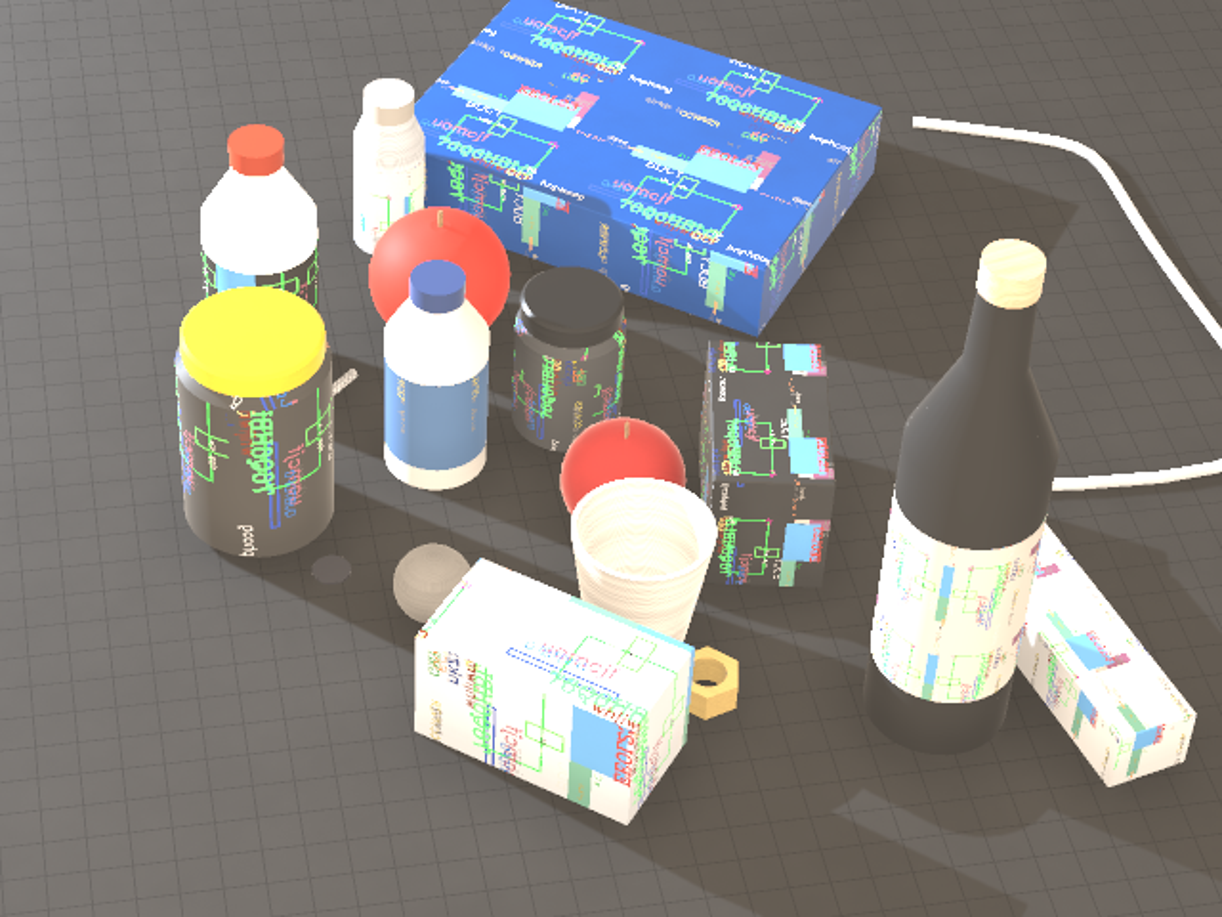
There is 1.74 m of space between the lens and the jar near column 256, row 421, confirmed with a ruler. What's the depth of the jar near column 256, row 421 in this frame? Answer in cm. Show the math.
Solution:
Depth = 174.0 cm (as stated)
No estimate is needed, so the answer is 174.0 cm.
